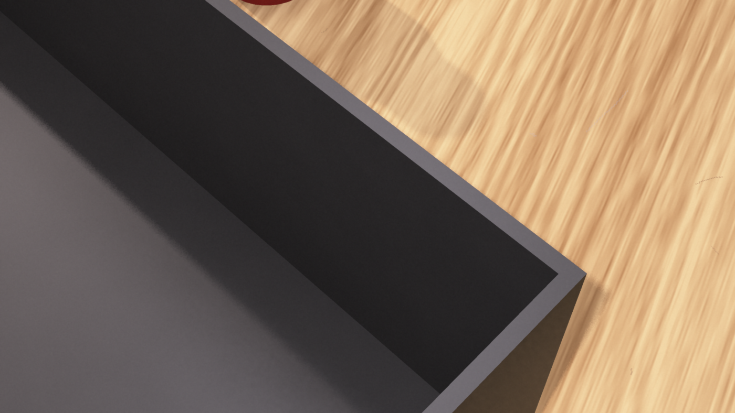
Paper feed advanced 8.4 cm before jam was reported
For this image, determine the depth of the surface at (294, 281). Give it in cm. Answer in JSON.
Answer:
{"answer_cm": 37.7}
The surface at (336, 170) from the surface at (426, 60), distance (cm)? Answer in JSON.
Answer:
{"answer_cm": 14.8}
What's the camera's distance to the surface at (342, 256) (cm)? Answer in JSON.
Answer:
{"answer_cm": 33.9}
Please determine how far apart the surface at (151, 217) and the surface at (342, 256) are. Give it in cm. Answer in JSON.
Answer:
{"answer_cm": 8.8}
